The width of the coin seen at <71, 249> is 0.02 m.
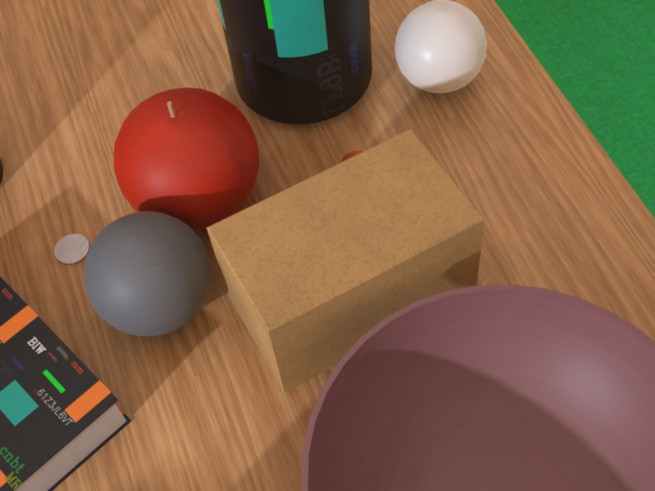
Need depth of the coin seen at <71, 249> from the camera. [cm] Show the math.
Real size = 2.0 cm (from the question)
Edge pixels: (55, 257), (88, 241)
Apparent size = sqrt((88 - 55)^2 + (257 - 241)^2) = 37 px
Focal length ≈ 930 px
Depth = focal length * real size / apparent size = 930 * 2.0 / 37 = 50.3 cm
